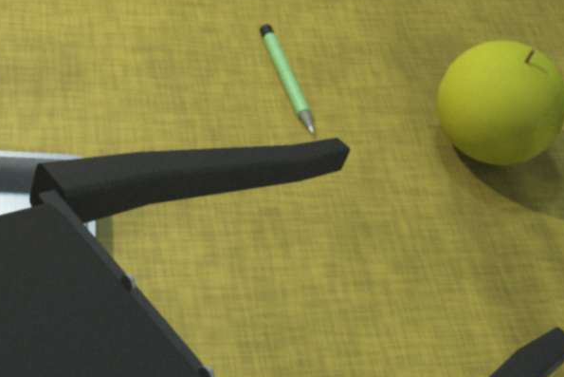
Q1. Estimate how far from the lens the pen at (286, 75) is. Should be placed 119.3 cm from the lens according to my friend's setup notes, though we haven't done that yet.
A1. about 64.2 cm

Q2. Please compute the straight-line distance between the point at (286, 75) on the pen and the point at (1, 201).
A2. about 21.5 cm

